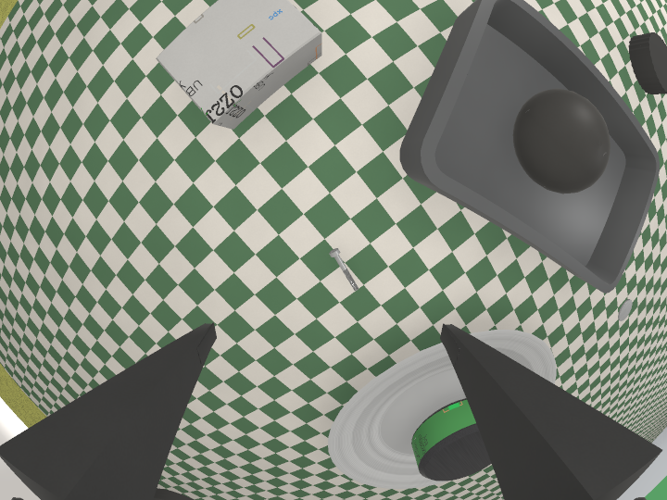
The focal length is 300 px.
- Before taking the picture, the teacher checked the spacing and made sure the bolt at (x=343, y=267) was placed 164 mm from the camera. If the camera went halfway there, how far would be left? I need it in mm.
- 82 mm
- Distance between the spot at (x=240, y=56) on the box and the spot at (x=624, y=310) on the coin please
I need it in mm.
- 377 mm
